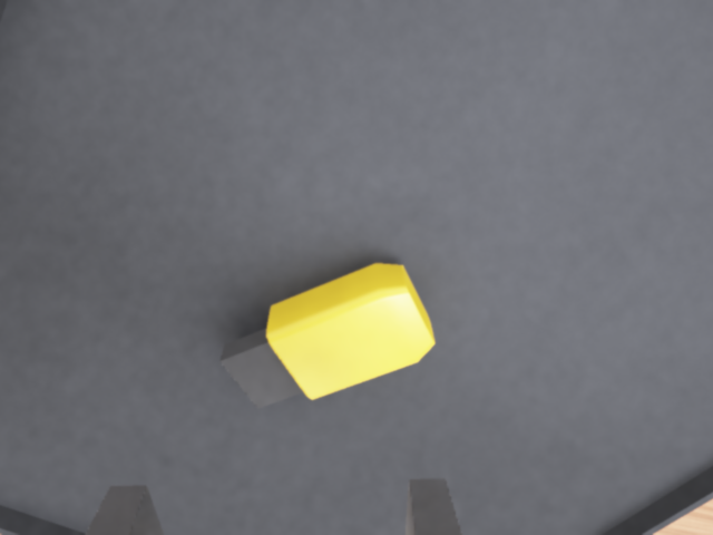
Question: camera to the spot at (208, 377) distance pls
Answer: The depth is 160 millimeters.

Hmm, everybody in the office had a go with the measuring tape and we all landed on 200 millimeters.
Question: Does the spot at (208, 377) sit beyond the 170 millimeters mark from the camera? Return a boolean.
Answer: True

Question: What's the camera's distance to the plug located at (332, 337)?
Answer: It's 168 millimeters away.

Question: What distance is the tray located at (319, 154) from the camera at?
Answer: 156 millimeters.

